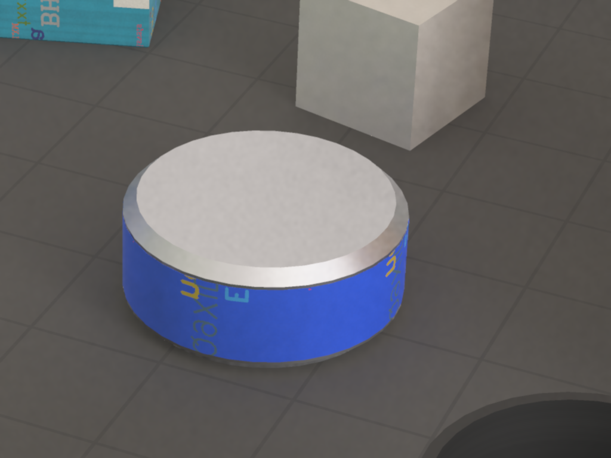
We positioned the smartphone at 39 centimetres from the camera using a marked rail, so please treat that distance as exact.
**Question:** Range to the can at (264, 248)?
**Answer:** about 69.9 centimetres

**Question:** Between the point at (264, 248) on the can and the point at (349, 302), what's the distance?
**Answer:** about 2.9 centimetres

